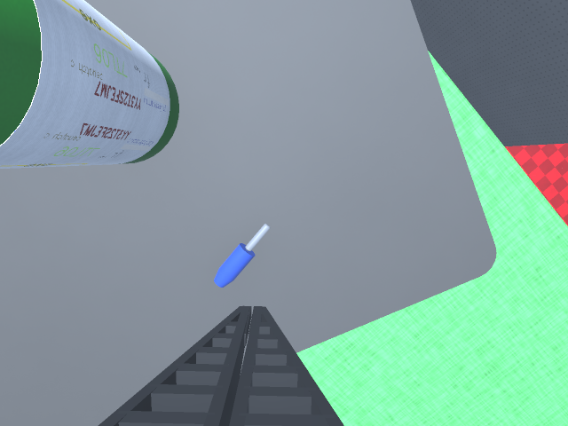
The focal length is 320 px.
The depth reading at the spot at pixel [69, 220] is 18 cm.
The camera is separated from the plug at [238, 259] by 18 cm.
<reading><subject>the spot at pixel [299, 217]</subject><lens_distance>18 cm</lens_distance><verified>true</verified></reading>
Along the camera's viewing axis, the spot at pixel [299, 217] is 18 cm out.
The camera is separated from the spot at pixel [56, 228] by 18 cm.
